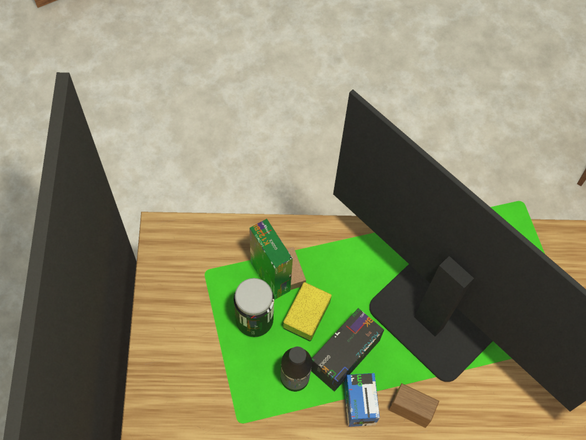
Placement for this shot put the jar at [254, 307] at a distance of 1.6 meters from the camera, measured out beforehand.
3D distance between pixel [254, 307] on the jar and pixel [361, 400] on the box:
0.26 meters.
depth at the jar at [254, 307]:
1.6 meters.
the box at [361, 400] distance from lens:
1.61 meters.
